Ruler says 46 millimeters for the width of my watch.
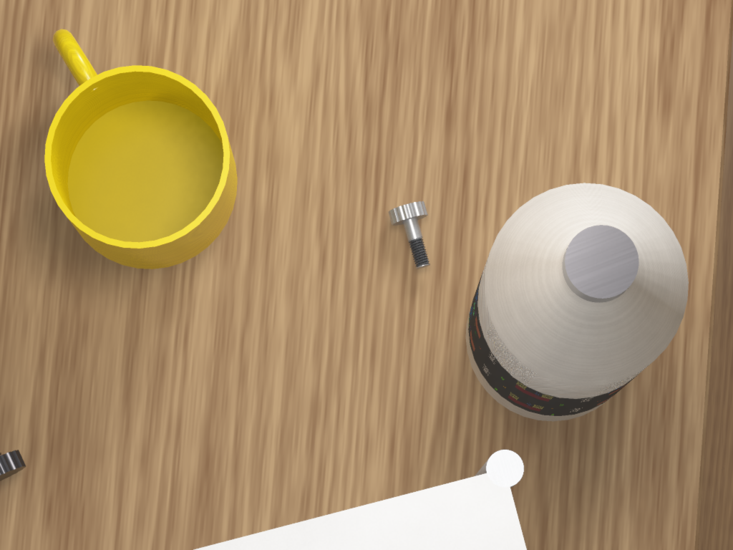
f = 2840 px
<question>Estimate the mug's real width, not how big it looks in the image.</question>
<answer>about 92 millimeters</answer>
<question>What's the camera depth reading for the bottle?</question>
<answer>about 1173 millimeters</answer>
